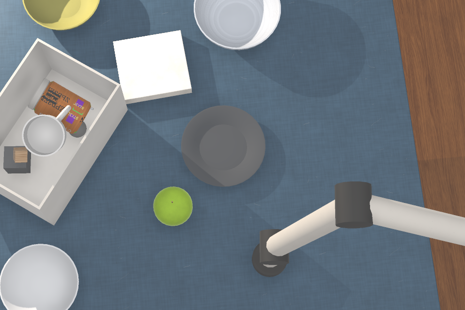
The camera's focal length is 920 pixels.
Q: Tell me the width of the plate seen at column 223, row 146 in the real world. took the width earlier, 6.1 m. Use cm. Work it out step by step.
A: 6.1 m can't be right, so I'll go by the picture.
Distance from the camera ≈ 200.9 cm
Endpoints: (181, 146), (265, 146)
Apparent span = 265 − 181 = 84 px
Physical span = distance from the camera × apparent span ÷ focal length = 200.9 × 84 ÷ 920 = 18.3 cm
